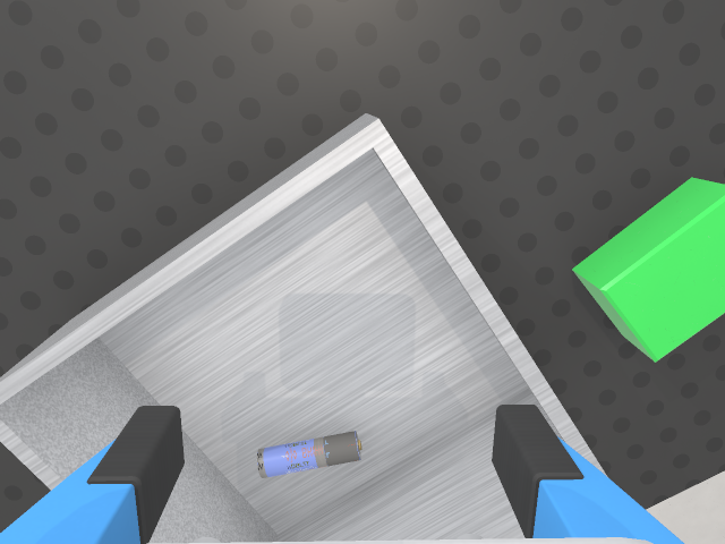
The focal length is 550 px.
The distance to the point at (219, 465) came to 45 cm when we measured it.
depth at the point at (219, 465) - 45 cm
